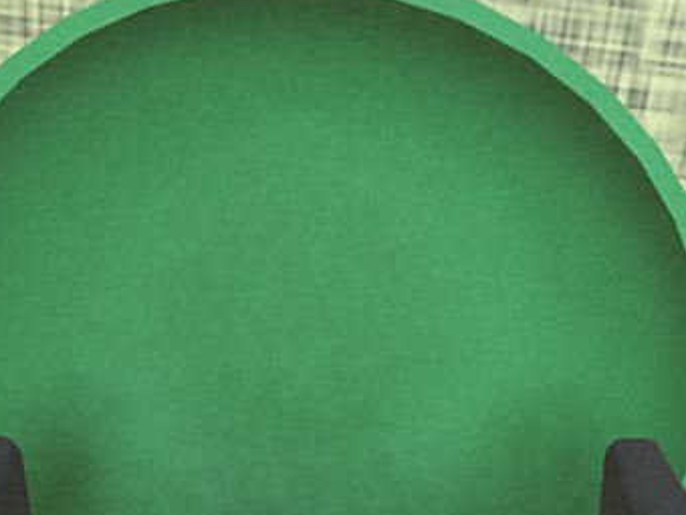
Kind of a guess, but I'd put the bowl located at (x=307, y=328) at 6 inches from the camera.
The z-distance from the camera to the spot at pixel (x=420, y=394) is 8 inches.
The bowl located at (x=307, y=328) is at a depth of 7 inches.
